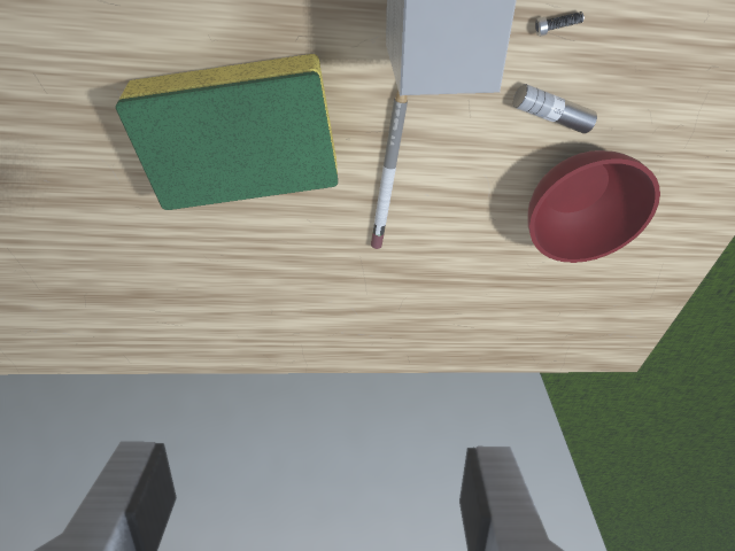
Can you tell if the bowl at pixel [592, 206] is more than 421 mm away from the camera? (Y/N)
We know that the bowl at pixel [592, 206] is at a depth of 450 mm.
Y
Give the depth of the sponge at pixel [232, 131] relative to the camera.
approx. 347 mm
